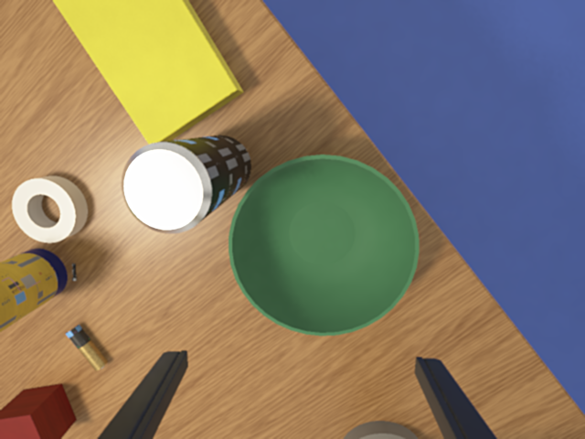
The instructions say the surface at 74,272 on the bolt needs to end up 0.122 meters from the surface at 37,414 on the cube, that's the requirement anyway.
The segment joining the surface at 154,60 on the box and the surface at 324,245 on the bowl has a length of 0.208 meters.
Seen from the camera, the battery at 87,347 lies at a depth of 0.389 meters.
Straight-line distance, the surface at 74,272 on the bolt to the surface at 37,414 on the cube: 0.146 meters.
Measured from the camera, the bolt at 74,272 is 0.379 meters away.
